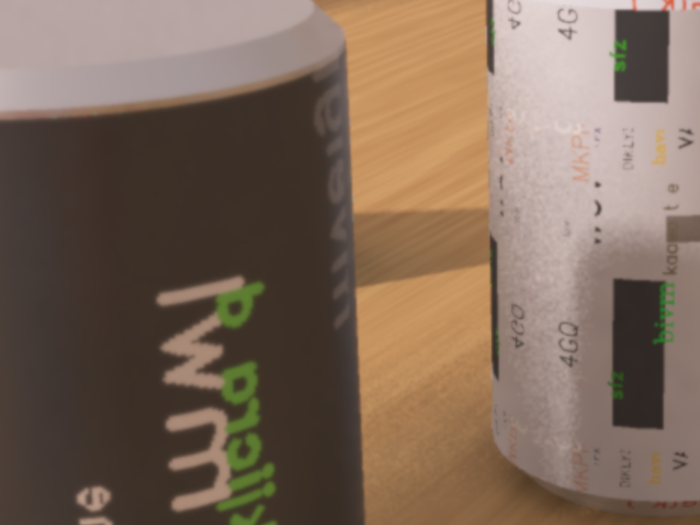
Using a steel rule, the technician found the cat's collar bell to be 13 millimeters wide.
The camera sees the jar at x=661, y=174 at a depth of 309 millimeters.
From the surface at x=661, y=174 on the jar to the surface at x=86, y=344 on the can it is 128 millimeters.
